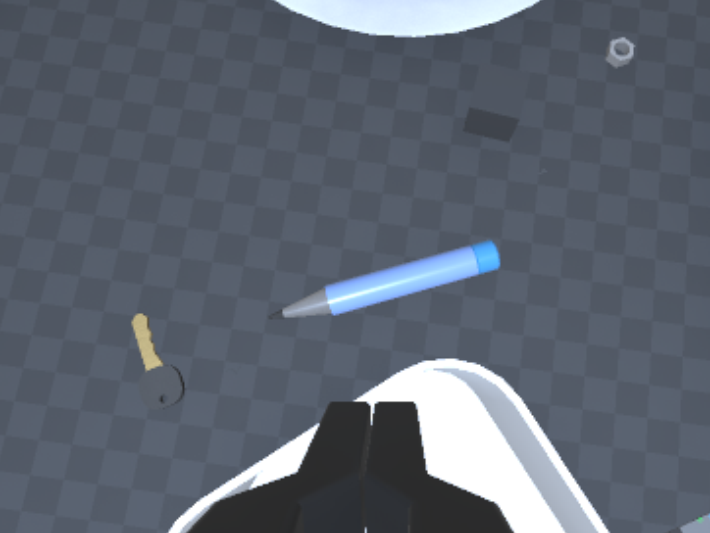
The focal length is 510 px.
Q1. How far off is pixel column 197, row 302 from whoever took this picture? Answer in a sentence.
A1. Measured from the camera, pixel column 197, row 302 is 10.8 inches away.

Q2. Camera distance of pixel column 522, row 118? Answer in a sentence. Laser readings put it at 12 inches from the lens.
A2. The depth of pixel column 522, row 118 is 12 inches.

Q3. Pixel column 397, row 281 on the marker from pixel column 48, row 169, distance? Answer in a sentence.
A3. Pixel column 397, row 281 on the marker and pixel column 48, row 169 are 8.5 inches apart.

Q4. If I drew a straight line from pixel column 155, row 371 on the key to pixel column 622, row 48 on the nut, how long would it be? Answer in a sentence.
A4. The segment joining pixel column 155, row 371 on the key and pixel column 622, row 48 on the nut has a length of 13.1 inches.

